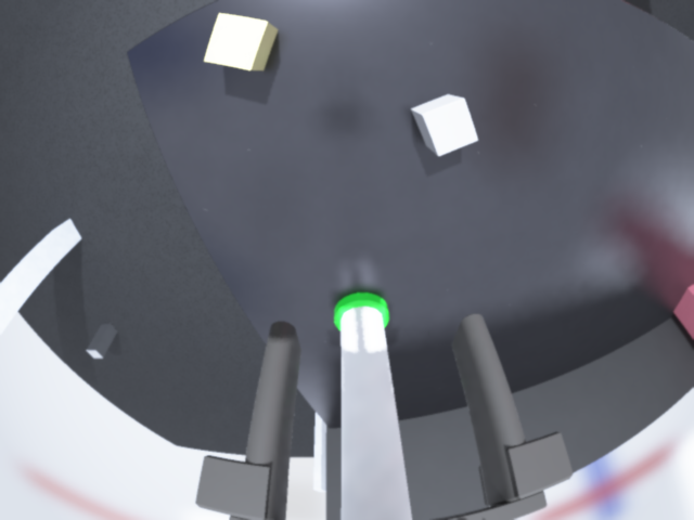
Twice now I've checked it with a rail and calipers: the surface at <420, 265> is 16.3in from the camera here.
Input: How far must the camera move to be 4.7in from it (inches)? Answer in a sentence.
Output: That would be 11.6in.
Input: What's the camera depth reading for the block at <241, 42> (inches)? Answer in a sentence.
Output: The depth is 7.6in.
